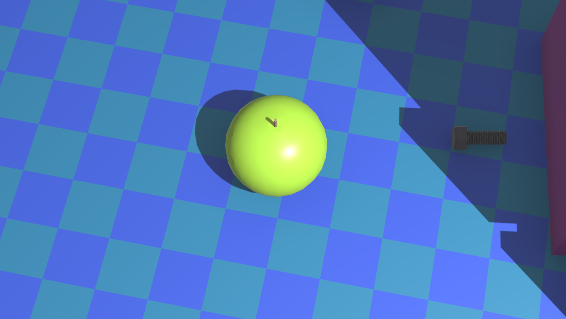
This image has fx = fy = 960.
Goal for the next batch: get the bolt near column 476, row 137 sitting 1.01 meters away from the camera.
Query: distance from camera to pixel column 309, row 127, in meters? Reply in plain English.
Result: The camera is separated from pixel column 309, row 127 by 0.726 meters.
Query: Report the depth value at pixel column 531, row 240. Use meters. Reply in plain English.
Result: The distance from the camera to pixel column 531, row 240 is 0.759 meters.
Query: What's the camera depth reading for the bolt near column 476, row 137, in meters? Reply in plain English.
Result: The camera depth at the bolt near column 476, row 137 is 0.779 meters.
